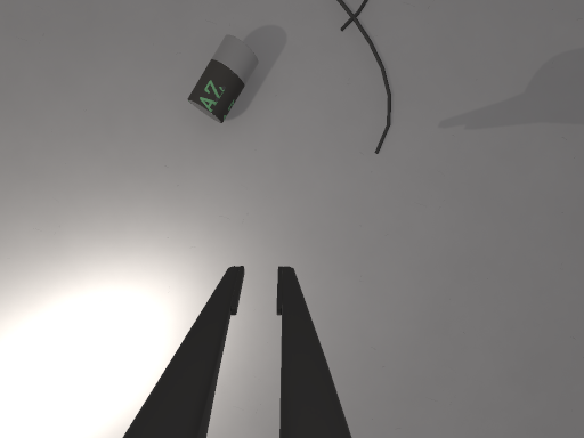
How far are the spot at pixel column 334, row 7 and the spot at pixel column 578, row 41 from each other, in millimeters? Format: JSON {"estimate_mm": 218}
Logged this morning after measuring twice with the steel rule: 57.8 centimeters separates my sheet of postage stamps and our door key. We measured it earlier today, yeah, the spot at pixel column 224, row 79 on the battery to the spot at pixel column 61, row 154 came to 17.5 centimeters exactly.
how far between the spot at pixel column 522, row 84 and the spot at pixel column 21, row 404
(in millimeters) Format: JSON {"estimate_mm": 554}
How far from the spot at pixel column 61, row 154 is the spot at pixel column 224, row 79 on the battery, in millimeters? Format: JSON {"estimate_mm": 175}
